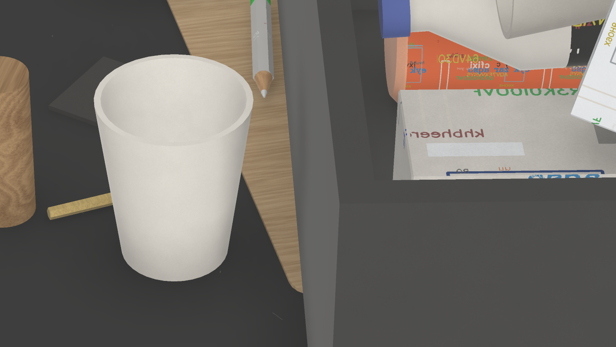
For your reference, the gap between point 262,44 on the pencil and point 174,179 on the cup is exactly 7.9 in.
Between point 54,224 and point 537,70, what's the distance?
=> about 9.9 in
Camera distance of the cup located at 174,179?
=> about 40.5 in
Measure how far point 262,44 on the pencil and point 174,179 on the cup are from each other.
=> 7.9 in
